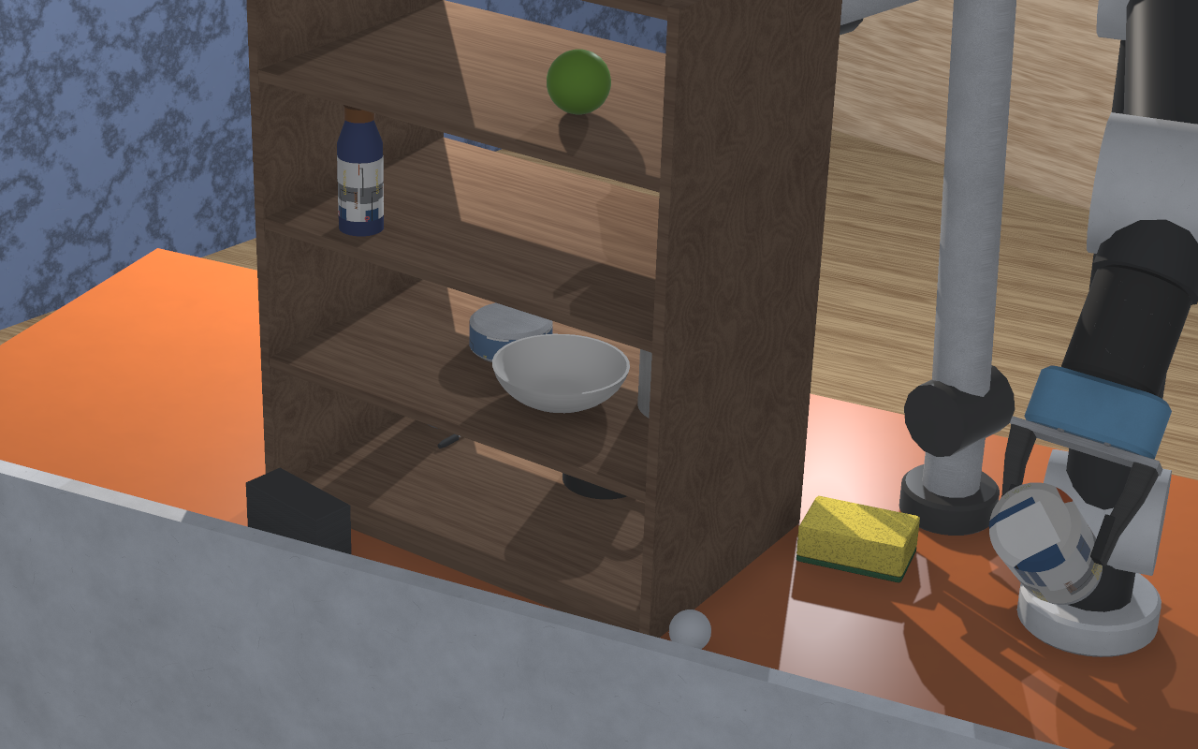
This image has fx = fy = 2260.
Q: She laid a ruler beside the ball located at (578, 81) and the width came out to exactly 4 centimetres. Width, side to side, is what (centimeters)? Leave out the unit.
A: 4
